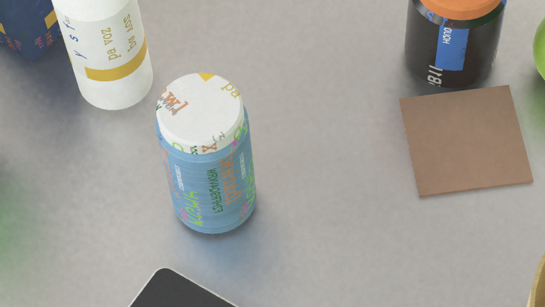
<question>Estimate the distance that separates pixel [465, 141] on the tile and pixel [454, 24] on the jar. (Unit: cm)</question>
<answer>approximately 9.8 cm</answer>
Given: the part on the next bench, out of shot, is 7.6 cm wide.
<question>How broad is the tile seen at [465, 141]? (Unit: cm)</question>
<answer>approximately 8.9 cm</answer>
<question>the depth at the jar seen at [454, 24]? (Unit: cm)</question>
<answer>approximately 93.9 cm</answer>
